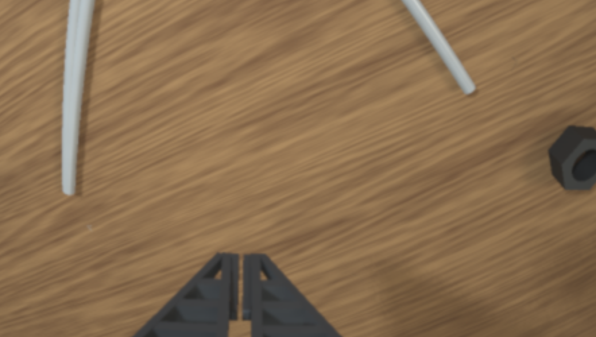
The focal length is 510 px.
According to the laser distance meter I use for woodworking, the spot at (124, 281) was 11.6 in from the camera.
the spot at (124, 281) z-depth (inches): 11.6
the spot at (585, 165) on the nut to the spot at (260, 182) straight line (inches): 7.4
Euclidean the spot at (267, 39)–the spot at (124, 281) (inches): 6.7
